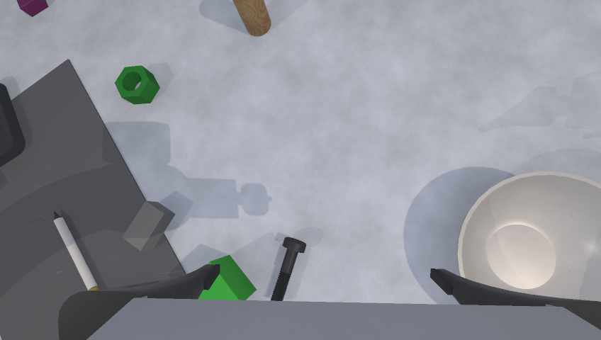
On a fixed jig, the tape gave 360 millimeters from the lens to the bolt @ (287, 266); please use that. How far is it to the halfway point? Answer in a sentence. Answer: That comes to 180 millimeters.
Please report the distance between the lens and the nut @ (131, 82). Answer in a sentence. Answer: Along the camera's viewing axis, the nut @ (131, 82) is 458 millimeters out.
